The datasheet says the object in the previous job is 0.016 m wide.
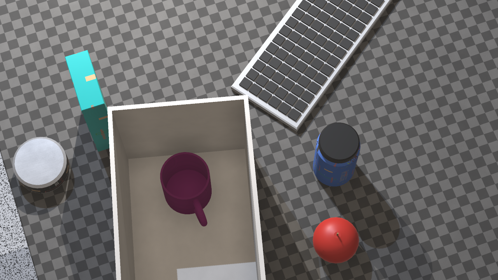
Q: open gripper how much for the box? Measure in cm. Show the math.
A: Depth ~ 161.9 cm
Edges: (79, 105), (103, 97)
Apparent span = sqrt((103 - 79)**2 + (105 - 97)**2) = 25 px
Focal length ~ 1110 px
Actual span = depth * apparent span / focal length = 161.9 * 25 / 1110 = 3.6 cm
